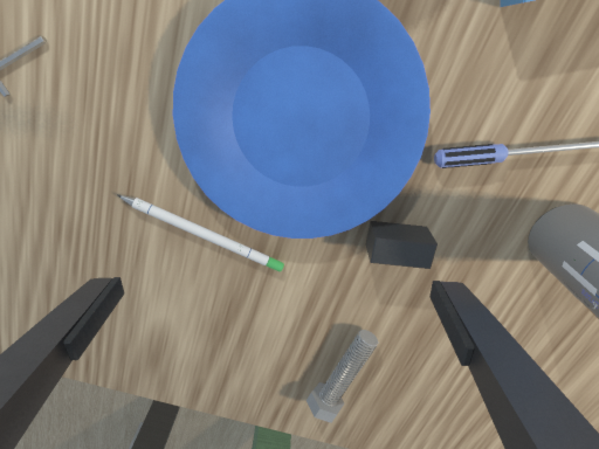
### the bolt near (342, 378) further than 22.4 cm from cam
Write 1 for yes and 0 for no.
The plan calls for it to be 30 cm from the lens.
1

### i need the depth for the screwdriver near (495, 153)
roughly 26.4 cm

